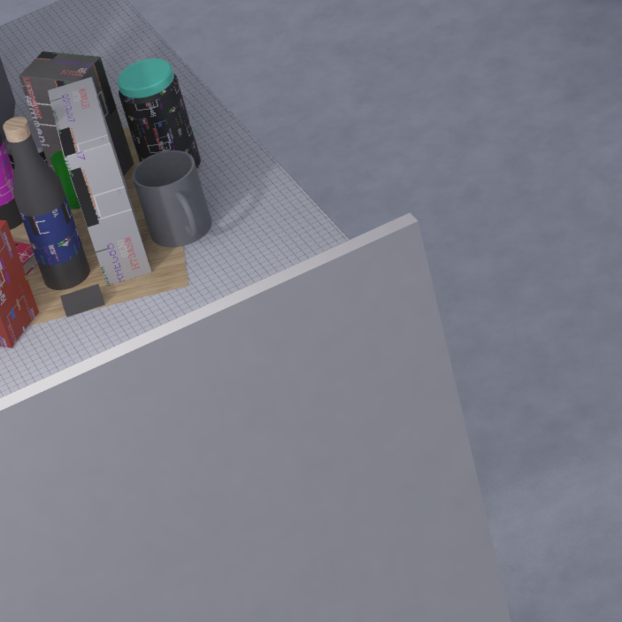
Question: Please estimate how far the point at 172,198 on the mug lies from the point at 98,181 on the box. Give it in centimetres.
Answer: Close to 12 centimeters.

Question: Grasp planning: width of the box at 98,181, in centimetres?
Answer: It measures about 6 centimeters.

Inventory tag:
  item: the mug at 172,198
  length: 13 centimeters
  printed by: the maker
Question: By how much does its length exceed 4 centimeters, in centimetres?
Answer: Going by the figure you gave, it's 9 centimeters.

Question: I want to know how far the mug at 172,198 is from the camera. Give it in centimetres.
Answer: The camera is 304 centimeters from the mug at 172,198.

